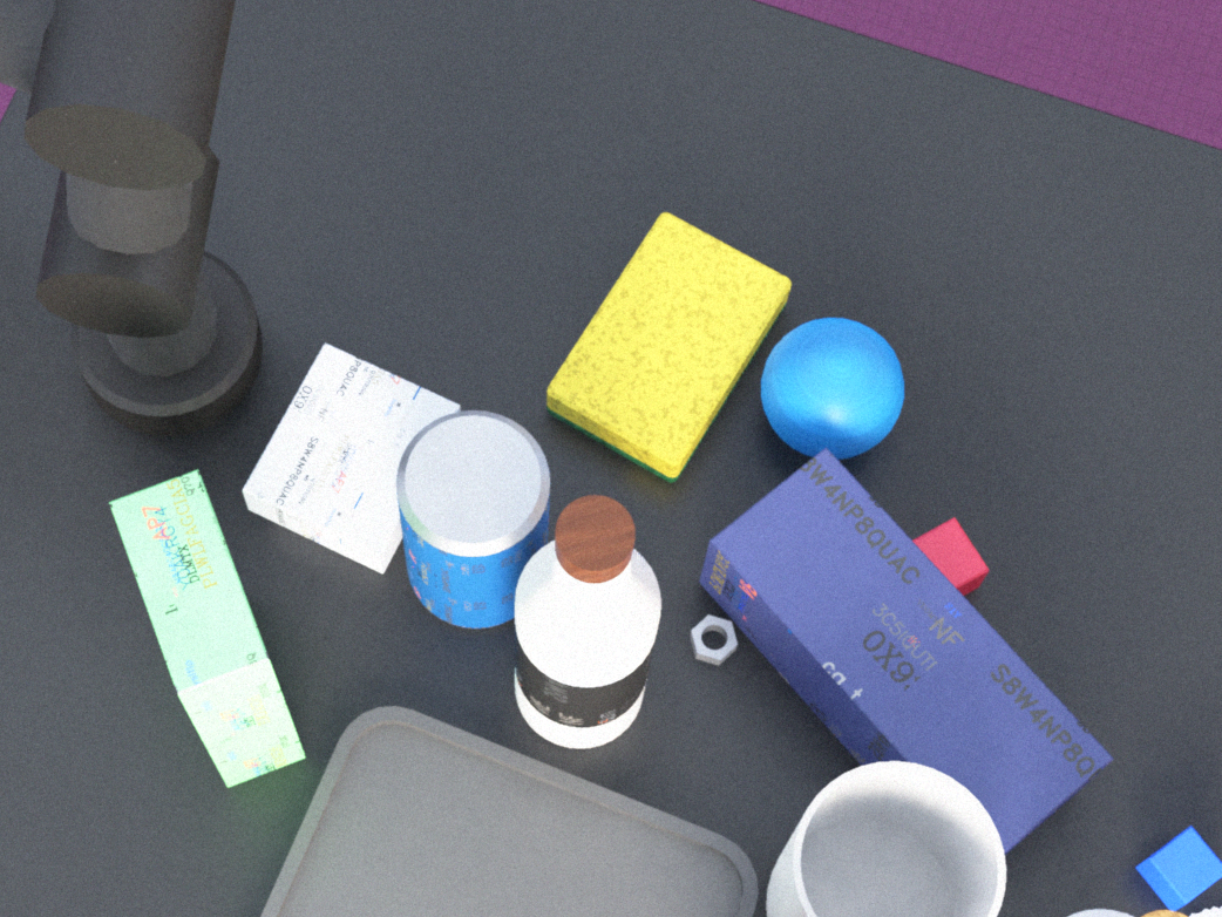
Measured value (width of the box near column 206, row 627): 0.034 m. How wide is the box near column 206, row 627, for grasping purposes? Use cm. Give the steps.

True size = 3.4 cm (from the question)
No estimate is needed, so the answer is 3.4 cm.
